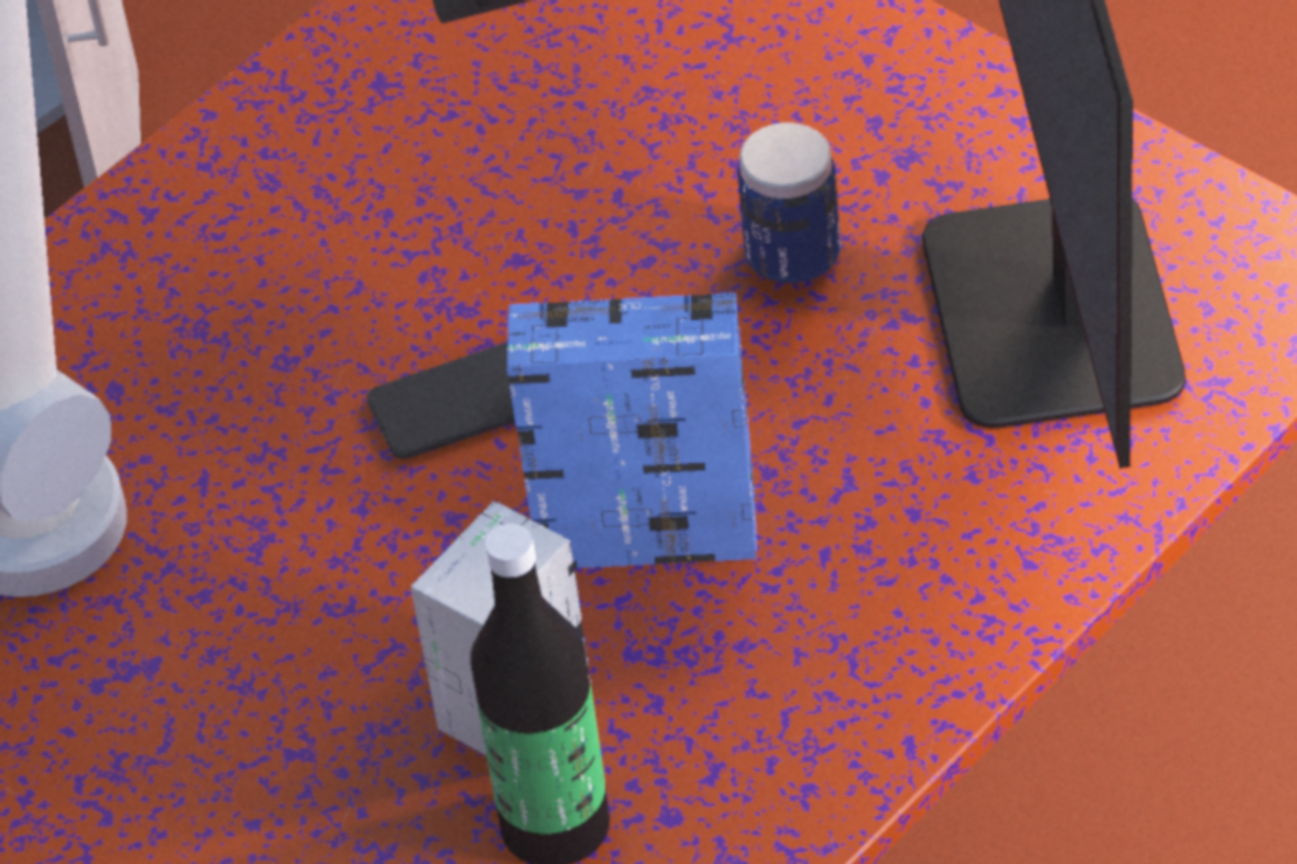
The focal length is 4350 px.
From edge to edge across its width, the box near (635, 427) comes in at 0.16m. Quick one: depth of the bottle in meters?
2.86m

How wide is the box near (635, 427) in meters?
0.16m

